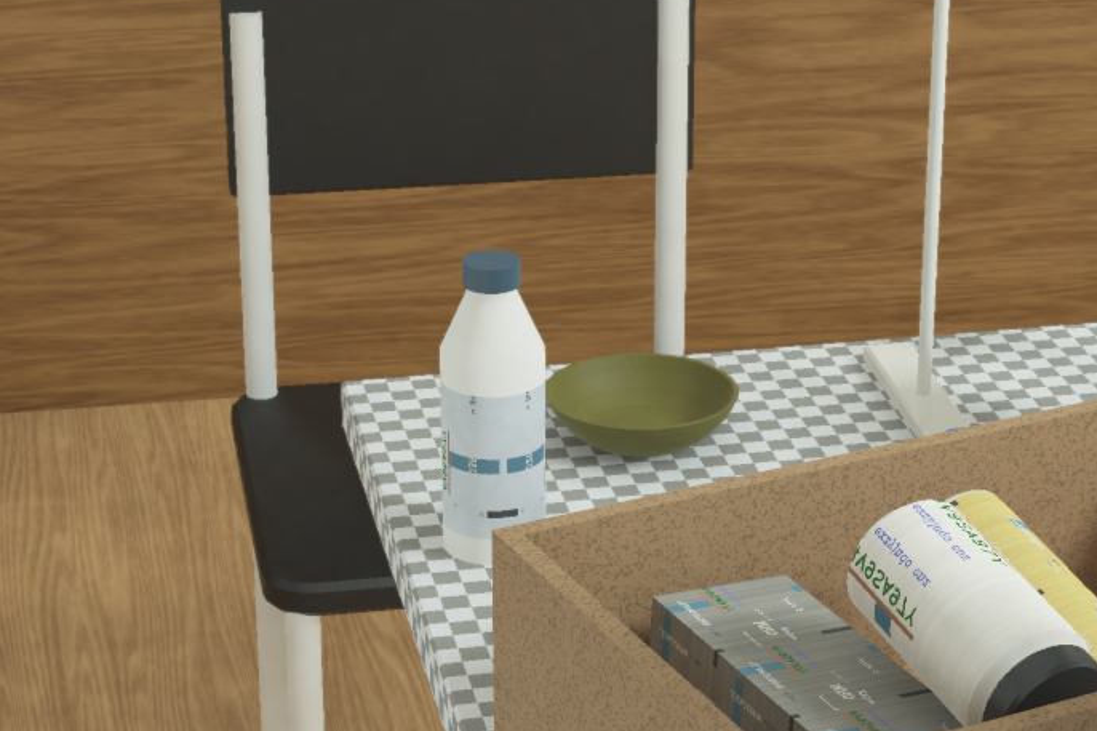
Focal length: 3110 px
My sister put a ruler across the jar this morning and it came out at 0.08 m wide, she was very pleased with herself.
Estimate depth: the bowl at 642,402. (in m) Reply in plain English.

It's 2.42 m away.

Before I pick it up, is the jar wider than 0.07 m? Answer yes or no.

yes

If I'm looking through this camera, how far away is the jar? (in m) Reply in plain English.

It's 1.71 m away.

